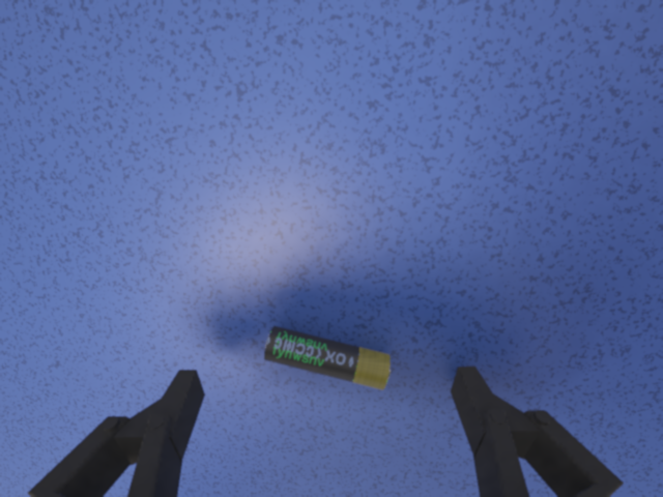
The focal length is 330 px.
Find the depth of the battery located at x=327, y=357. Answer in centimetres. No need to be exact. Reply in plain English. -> About 13 centimeters from the camera.
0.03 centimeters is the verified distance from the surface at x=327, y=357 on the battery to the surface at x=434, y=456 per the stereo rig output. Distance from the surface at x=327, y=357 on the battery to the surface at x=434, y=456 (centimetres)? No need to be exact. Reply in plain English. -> That 0.03 centimeters doesn't fit this picture. I'd estimate 8 centimeters.
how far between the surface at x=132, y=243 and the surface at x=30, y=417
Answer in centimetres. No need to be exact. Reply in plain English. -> My estimate is 14 centimeters.
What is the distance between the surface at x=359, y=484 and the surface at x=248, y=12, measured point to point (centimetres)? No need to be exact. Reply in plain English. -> roughly 21 centimeters
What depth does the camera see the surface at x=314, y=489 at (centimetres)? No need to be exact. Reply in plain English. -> I'd say 18 centimeters.
